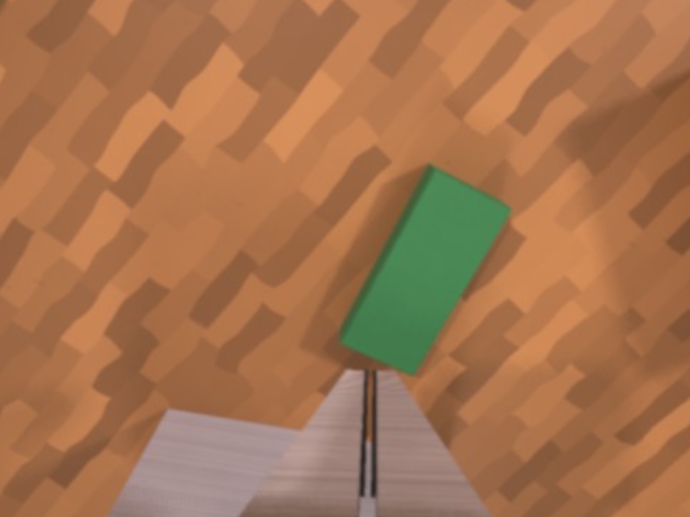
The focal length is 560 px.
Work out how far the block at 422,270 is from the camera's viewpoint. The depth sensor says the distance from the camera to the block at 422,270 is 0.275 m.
The stated value is 0.275 m.
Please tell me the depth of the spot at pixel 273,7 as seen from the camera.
The camera is 0.26 m from the spot at pixel 273,7.
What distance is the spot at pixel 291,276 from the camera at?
The depth is 0.3 m.
